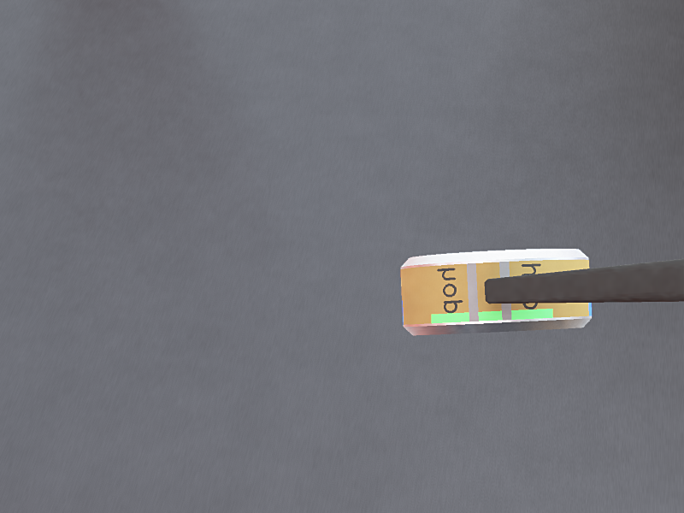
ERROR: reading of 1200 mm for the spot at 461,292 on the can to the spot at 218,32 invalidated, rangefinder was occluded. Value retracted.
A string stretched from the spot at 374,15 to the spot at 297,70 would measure 195 mm.
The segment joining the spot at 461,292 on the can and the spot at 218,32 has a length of 2032 mm.
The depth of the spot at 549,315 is 749 mm.
